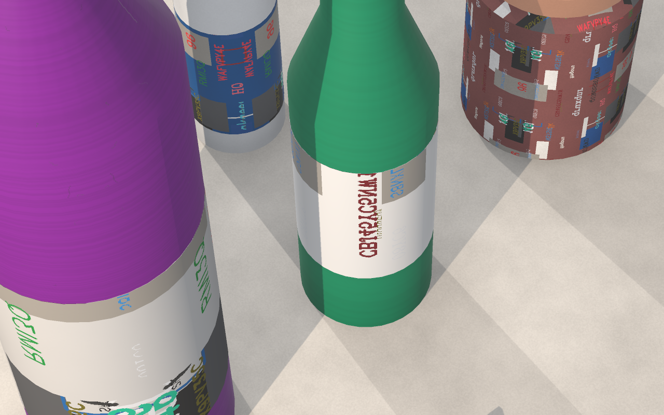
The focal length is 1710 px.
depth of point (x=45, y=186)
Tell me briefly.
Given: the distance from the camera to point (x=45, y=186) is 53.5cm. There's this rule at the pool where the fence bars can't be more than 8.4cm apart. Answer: That's given as 53.5cm.
